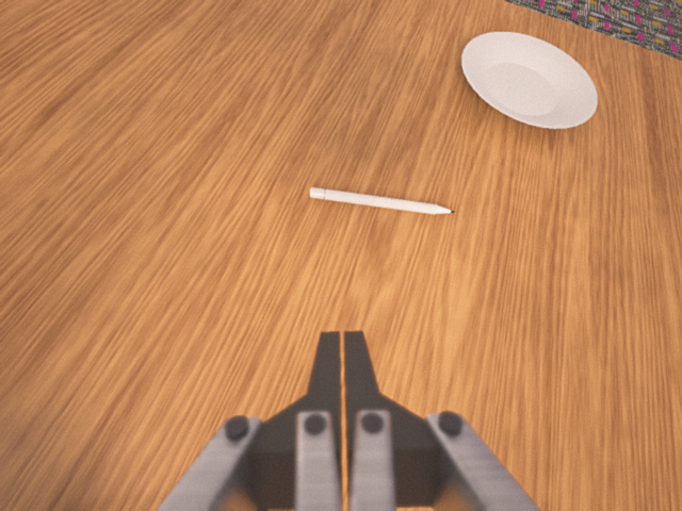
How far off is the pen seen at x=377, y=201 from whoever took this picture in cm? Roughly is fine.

It's about 24 centimeters away.

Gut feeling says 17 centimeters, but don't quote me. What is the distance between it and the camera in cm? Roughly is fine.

Roughly 24 centimeters from the viewpoint.

